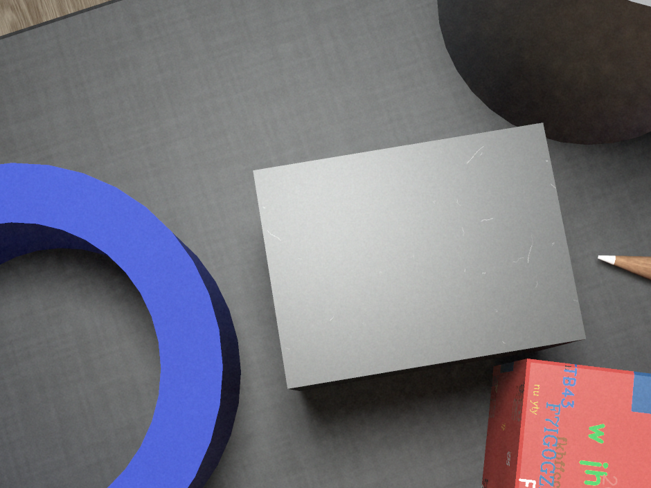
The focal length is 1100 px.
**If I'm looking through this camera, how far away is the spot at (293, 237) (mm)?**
about 262 mm

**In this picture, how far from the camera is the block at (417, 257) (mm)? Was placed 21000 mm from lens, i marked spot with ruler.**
Roughly 261 mm. The 21000 mm figure must have the wrong number or unit.

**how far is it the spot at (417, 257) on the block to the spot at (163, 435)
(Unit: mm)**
about 77 mm

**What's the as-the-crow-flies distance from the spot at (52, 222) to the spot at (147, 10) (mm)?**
about 89 mm

